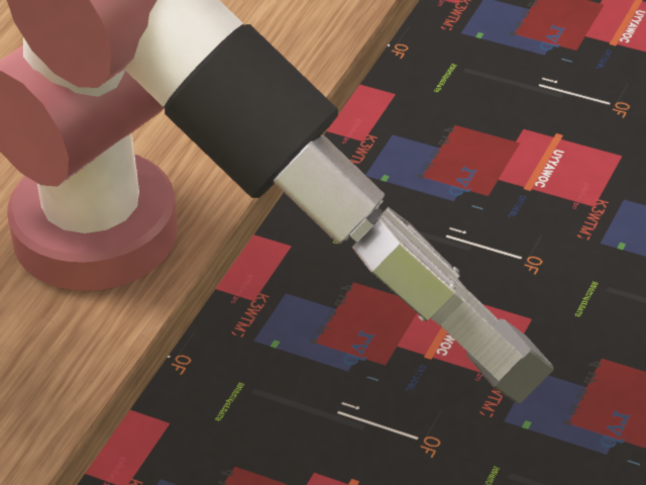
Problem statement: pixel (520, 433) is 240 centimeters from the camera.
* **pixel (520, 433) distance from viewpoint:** 240 centimeters
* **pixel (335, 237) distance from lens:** 122 centimeters
